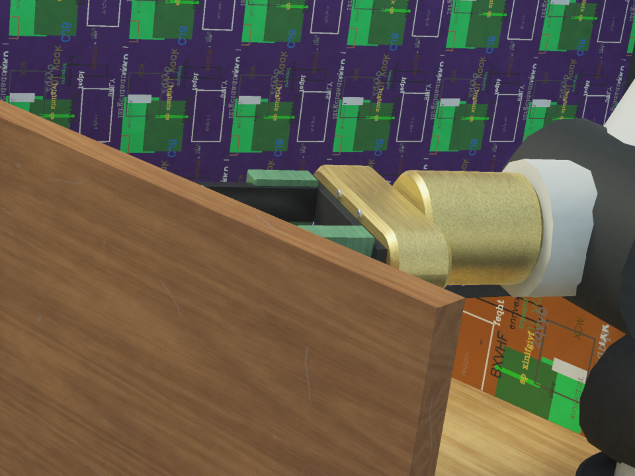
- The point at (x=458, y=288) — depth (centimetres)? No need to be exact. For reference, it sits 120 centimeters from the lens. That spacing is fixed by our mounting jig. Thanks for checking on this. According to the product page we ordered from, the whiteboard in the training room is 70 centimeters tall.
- 120 centimeters.
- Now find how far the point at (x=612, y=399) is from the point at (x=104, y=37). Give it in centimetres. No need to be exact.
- I get 49 centimeters.
